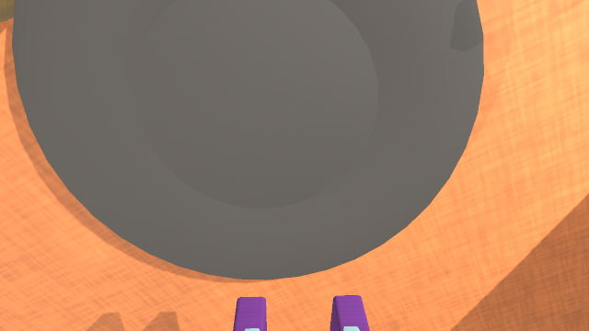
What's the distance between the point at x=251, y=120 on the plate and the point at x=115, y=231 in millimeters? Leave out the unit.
93

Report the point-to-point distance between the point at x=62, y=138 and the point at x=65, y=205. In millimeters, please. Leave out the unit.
52

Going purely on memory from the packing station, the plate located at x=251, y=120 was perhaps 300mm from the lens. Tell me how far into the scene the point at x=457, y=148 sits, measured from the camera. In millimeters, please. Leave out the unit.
167

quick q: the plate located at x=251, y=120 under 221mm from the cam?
yes

